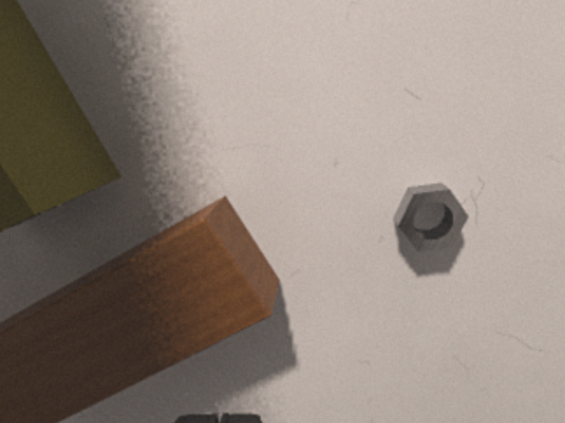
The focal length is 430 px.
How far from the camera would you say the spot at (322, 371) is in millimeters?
135
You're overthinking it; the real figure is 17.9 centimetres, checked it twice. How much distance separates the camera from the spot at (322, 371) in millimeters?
179
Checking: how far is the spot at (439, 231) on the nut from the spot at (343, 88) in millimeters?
61
